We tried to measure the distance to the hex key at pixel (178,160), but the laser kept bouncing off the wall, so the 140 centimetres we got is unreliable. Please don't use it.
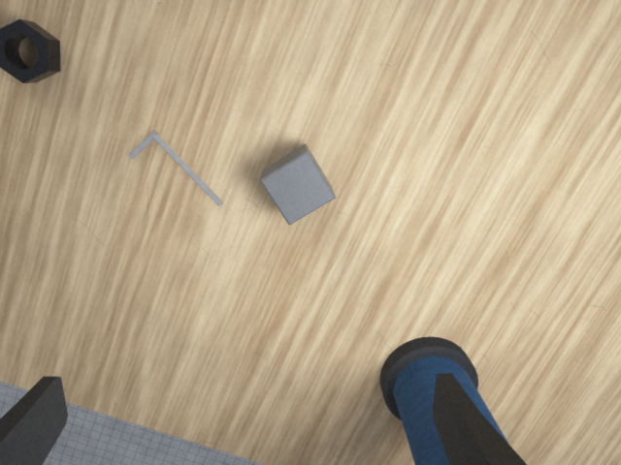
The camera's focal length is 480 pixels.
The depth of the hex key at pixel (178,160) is 39.1 centimetres.
